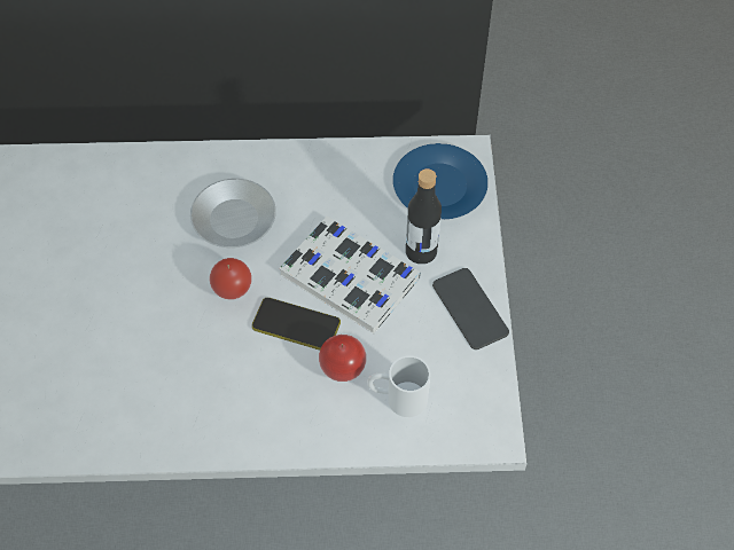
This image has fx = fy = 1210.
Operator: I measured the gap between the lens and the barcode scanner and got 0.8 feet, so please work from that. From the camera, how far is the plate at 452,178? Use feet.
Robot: The plate at 452,178 has a depth from the camera of 7.7 feet.
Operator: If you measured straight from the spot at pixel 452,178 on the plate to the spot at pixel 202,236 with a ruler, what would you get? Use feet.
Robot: The Euclidean distance from the spot at pixel 452,178 on the plate to the spot at pixel 202,236 measures 1.6 feet.
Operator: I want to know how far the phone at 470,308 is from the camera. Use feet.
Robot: The z-distance from the camera to the phone at 470,308 is 7.2 feet.
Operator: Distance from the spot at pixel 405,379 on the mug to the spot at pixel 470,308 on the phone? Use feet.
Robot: Between the spot at pixel 470,308 on the phone and the spot at pixel 405,379 on the mug, the distance is 0.6 feet.
